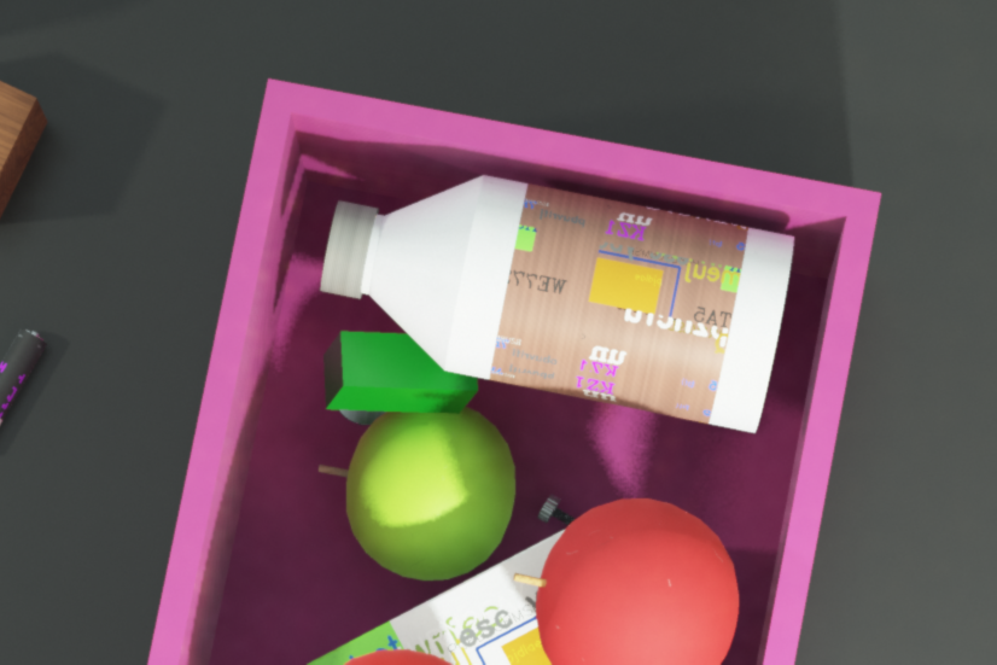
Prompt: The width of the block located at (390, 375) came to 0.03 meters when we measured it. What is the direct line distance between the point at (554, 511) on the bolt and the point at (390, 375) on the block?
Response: 0.11 meters

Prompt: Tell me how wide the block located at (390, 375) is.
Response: 0.03 meters

